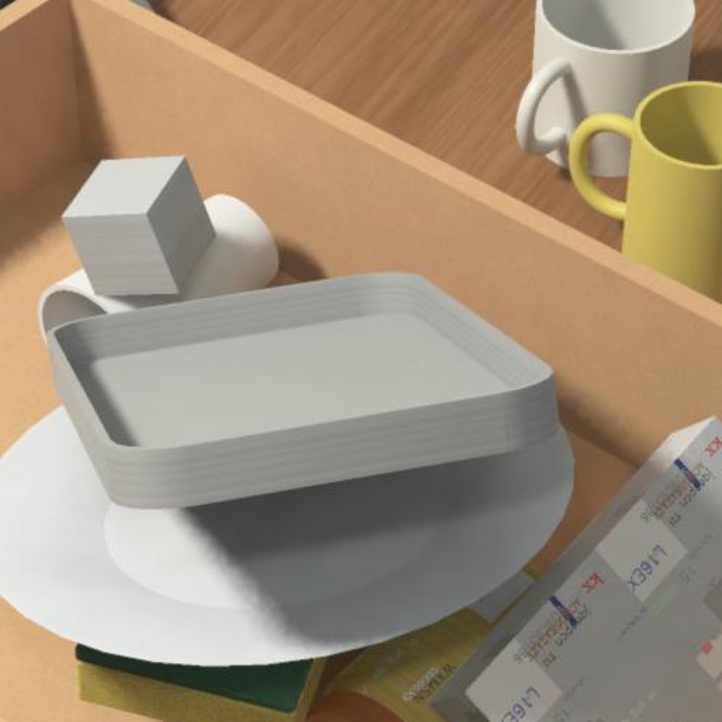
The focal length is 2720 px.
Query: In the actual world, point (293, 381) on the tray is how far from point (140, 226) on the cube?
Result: My estimate is 14.2 cm.
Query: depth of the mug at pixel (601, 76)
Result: I'd say 147.2 cm.
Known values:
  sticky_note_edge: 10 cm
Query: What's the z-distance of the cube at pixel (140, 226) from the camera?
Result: Close to 128.5 cm.
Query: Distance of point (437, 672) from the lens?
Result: Somewhere near 115.6 cm.
